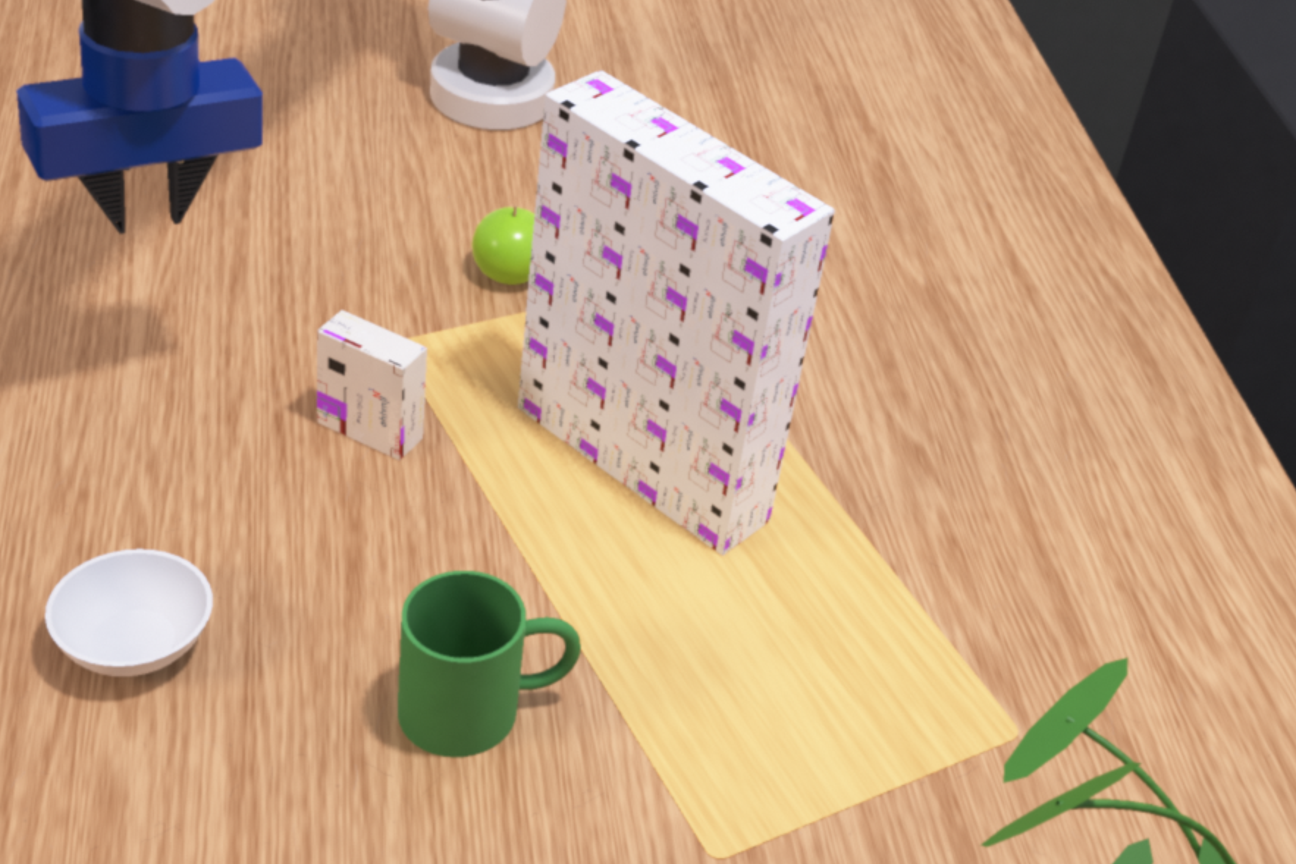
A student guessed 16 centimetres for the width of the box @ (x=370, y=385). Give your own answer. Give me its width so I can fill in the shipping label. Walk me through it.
Distance from the camera ≈ 128.8 cm
Endpoints: (318, 362), (423, 408)
Size in pixels = √((423 − 318)² + (408 − 362)²) = 115 px
Focal length ≈ 1830 px
Actual size = distance from the camera × size in pixels ÷ focal length = 128.8 × 115 ÷ 1830 = 8.1 cm
